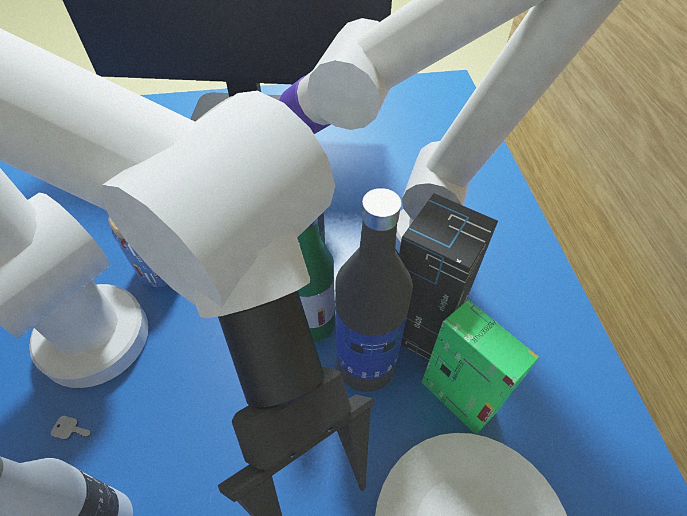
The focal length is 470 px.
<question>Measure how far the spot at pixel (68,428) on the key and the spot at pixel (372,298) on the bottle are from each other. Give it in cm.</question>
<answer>I get 40.9 cm.</answer>
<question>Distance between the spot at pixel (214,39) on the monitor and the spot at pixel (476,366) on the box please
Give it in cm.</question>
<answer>Looks like 64.9 cm.</answer>
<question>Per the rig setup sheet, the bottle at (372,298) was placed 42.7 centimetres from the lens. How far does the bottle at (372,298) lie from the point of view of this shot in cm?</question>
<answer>The depth is 42.7 cm.</answer>
